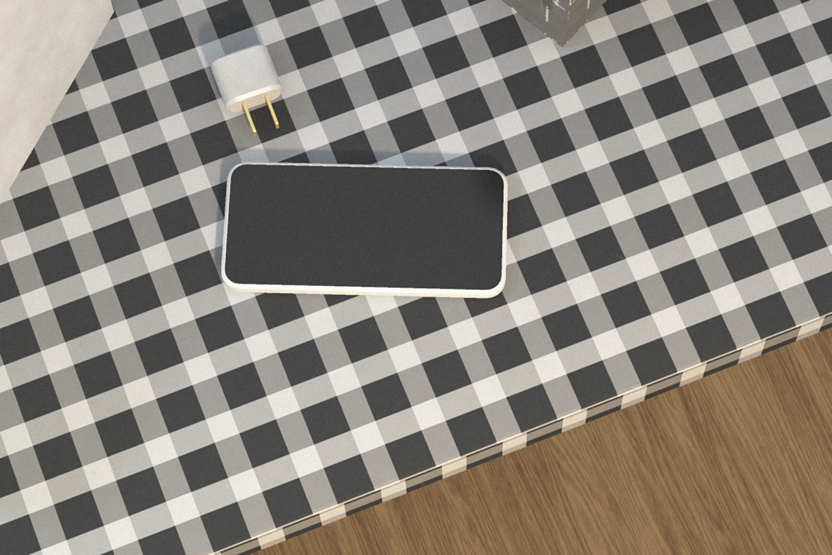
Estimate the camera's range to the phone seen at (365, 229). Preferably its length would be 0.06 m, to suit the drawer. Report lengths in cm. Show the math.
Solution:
Real size ≈ 14.9 cm
Edges: (224, 226), (506, 233)
Size in the image = √((506 - 224)² + (233 - 226)²) = 282 px
Focal length ≈ 2450 px
Distance from the camera = focal length × real size / size in the image = 2450 × 14.9 / 282 = 129.5 cm
